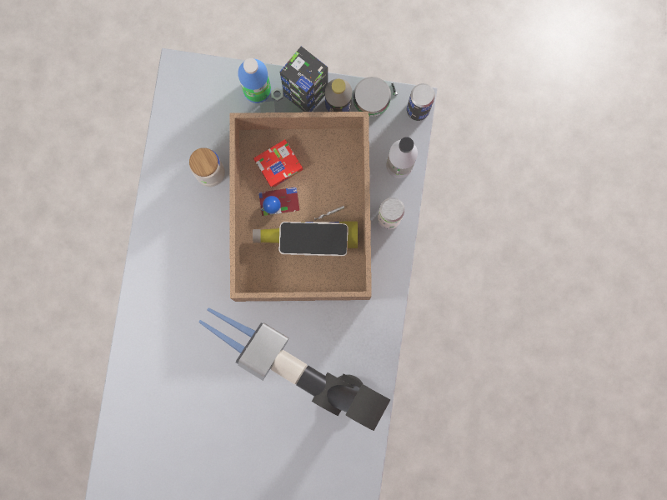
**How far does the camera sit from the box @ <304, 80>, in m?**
2.23 meters

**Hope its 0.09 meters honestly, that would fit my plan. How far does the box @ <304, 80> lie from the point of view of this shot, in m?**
2.23 meters

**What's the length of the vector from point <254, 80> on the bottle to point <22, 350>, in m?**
1.43 meters

